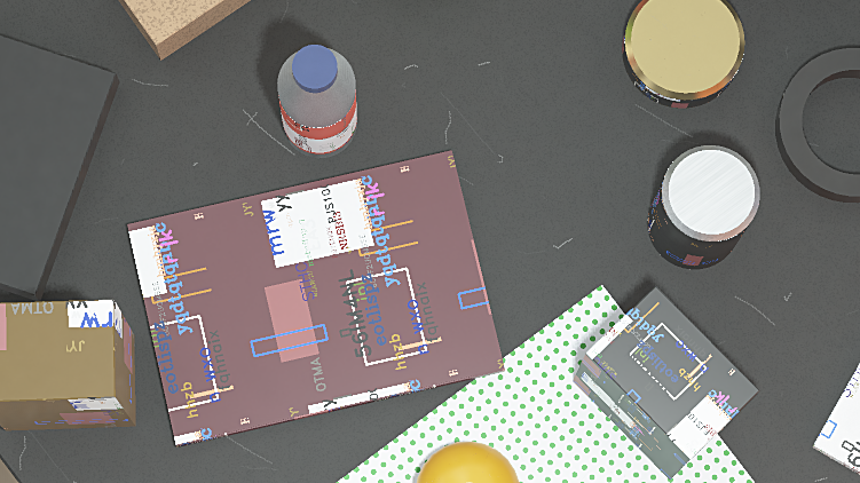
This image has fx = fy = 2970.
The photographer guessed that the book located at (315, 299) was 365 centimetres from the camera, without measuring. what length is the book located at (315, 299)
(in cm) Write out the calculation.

Depth ≈ 209.2 cm
Endpoints: (153, 335), (477, 260)
Apparent span = √((477 - 153)² + (335 - 260)²) = 333 px
True span = depth · apparent span / focal length = 209.2 · 333 / 2970 = 23.5 cm
